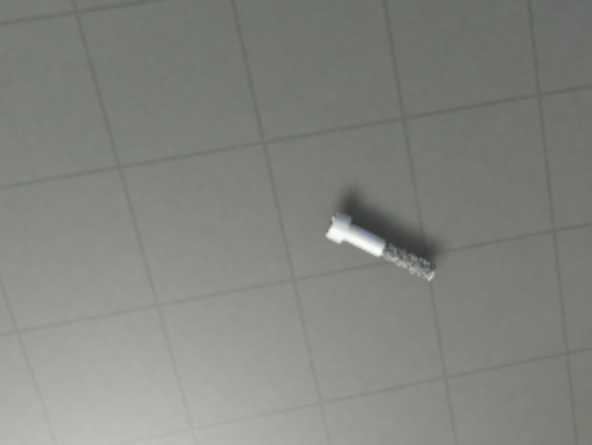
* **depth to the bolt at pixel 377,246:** 195 mm
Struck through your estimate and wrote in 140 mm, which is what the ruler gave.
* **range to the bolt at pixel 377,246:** 140 mm
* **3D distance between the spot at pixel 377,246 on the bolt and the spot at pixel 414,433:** 43 mm
